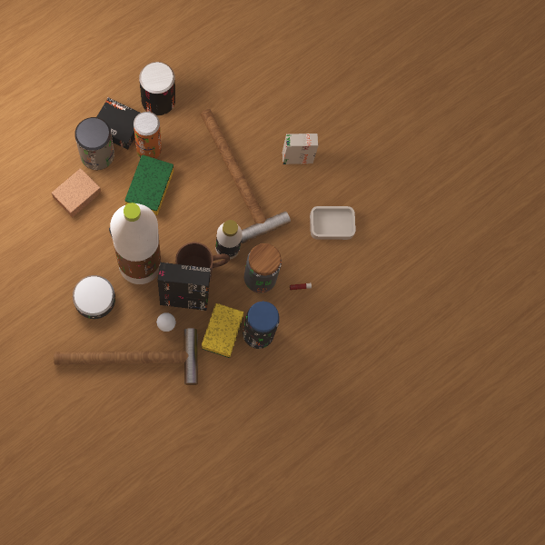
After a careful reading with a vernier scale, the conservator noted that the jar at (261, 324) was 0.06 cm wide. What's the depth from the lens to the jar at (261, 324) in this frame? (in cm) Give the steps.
0.06 cm can't be right, so I'll go by the picture.
Real span ≈ 5.9 cm
Opposite edges: (245, 319), (275, 329)
Span in the image = sqrt((275 - 245)^2 + (329 - 319)^2) = 32 px
Focal length ≈ 980 px
Depth = focal length * real span / span in the image = 980 * 5.9 / 32 = 180.7 cm
